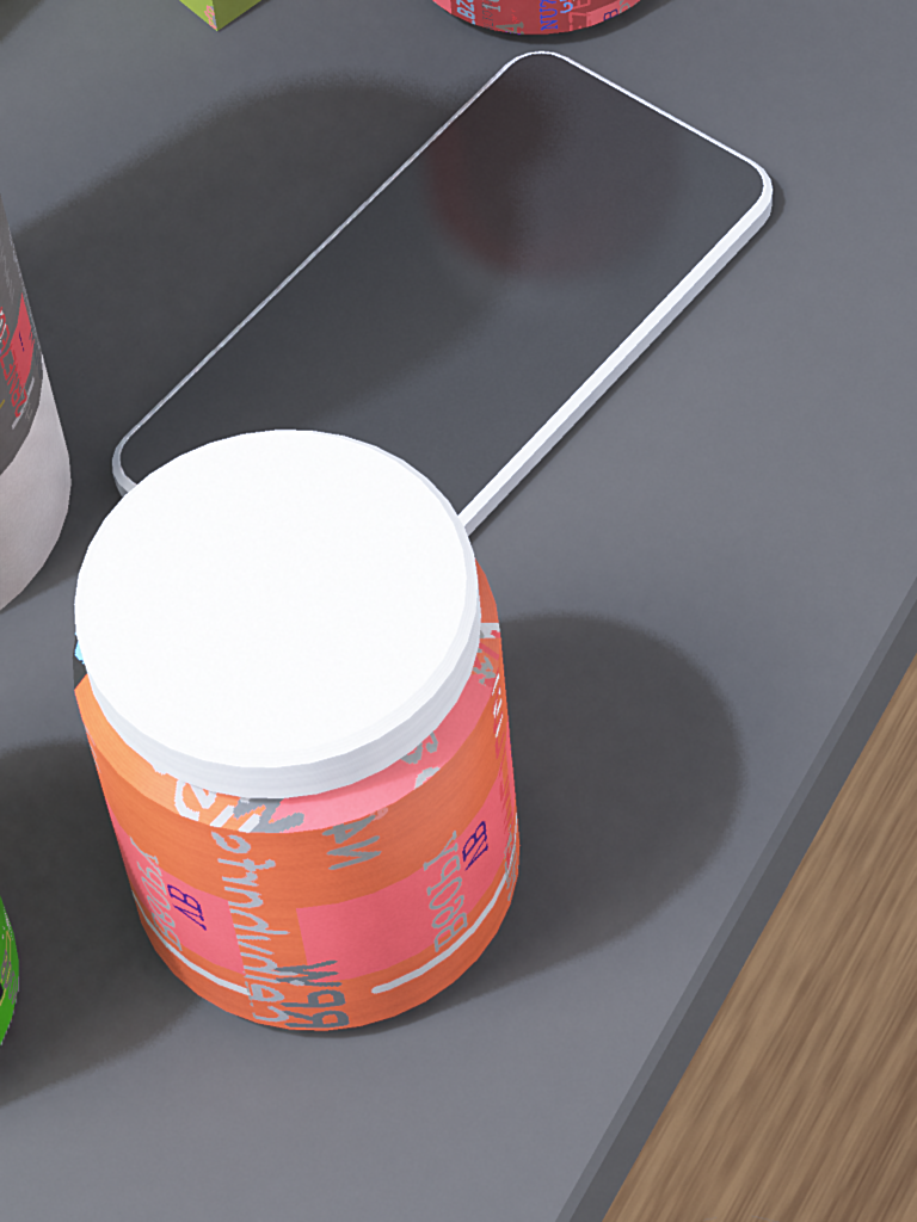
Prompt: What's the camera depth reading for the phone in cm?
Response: 79.6

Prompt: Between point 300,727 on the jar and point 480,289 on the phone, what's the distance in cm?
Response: 20.3

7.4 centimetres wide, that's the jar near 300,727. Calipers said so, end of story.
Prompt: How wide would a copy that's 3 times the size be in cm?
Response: 22.2

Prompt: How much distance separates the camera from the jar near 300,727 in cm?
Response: 58.7

